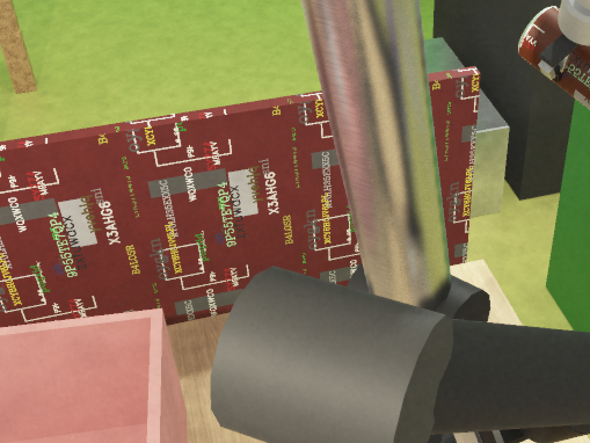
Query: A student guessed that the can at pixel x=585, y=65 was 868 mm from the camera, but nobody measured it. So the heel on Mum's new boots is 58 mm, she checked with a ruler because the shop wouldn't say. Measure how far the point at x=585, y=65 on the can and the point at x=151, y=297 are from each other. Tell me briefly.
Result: Around 652 mm, point to point.
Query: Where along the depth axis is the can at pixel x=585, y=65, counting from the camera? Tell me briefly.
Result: It's about 936 mm away.
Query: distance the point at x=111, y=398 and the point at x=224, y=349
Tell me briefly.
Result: I'd say 663 mm.
